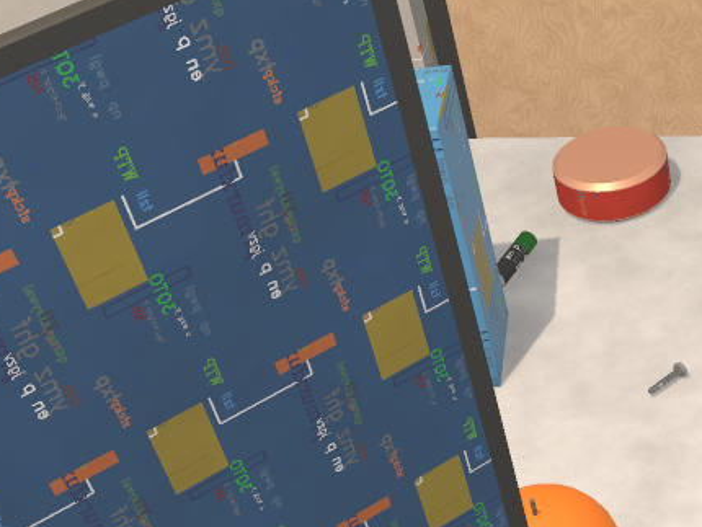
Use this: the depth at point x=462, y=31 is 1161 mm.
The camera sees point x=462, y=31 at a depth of 1161 mm.
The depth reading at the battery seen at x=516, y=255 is 778 mm.
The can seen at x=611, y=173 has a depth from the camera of 788 mm.
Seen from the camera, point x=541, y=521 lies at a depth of 533 mm.
